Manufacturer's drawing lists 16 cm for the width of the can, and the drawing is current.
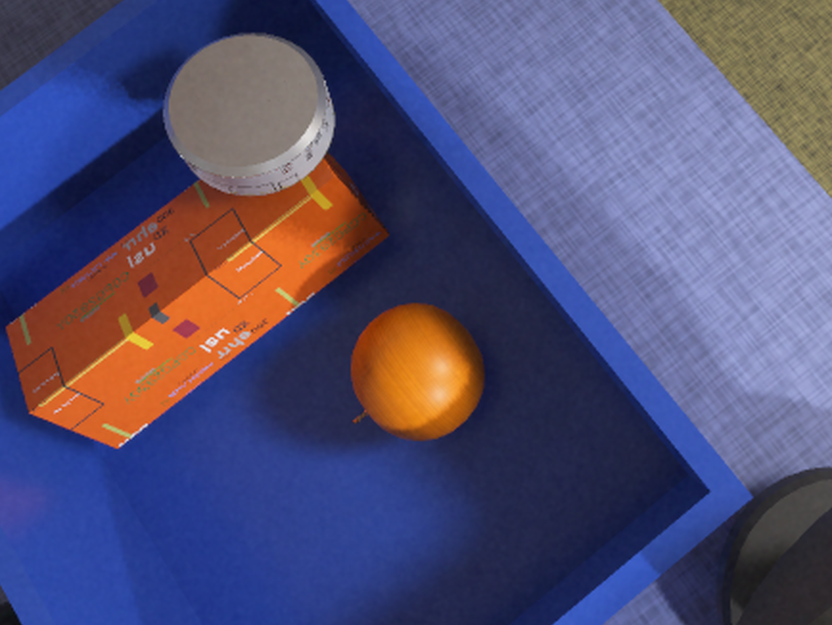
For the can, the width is 16 cm.
